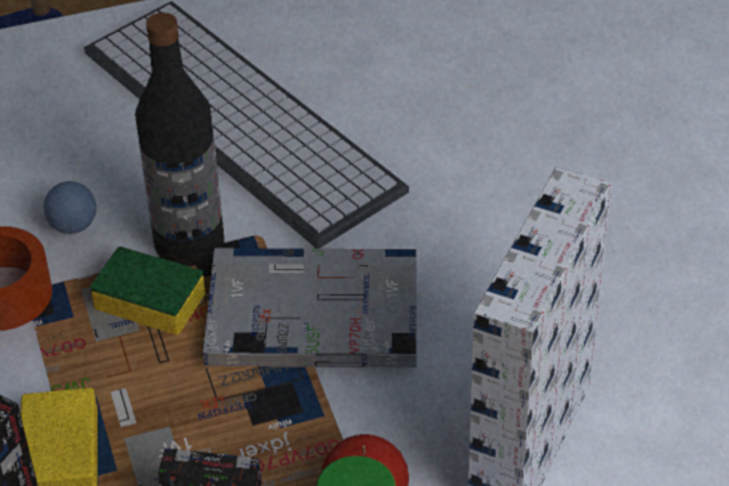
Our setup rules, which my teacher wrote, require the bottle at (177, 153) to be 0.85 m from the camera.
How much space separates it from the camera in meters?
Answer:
1.85
